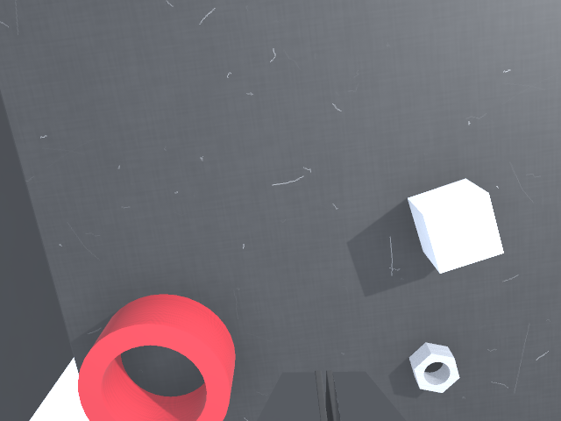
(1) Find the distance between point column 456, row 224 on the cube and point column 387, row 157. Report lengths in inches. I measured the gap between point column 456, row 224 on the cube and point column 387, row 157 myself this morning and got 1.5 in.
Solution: 1.5 in
